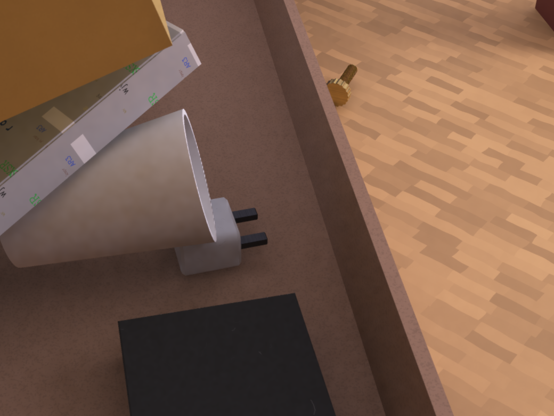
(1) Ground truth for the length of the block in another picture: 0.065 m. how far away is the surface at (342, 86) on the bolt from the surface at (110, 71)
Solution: 0.326 m
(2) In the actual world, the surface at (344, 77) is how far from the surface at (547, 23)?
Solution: 0.192 m
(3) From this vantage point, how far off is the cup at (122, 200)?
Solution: 0.467 m
